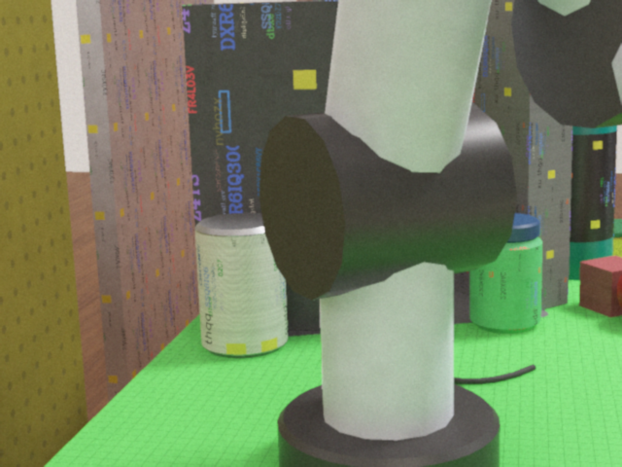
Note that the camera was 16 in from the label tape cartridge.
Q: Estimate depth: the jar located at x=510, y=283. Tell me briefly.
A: About 35 in.
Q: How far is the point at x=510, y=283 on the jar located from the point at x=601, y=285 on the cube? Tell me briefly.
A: Somewhere around 4 in.
